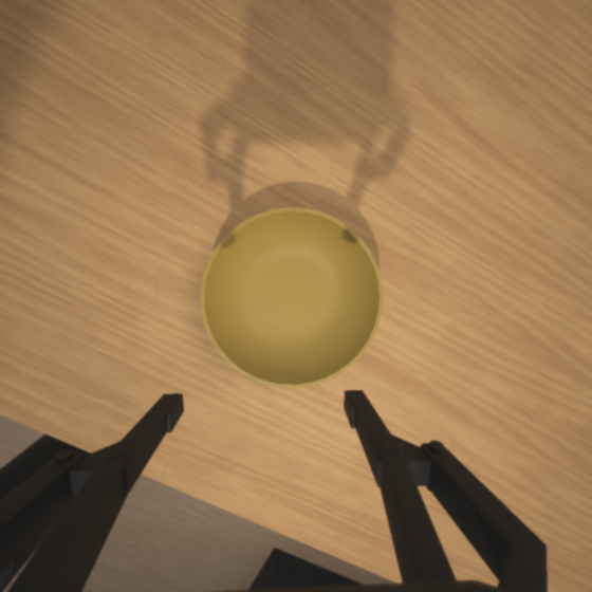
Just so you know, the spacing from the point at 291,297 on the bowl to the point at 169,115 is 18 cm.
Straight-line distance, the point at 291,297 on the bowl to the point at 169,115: 18 cm.
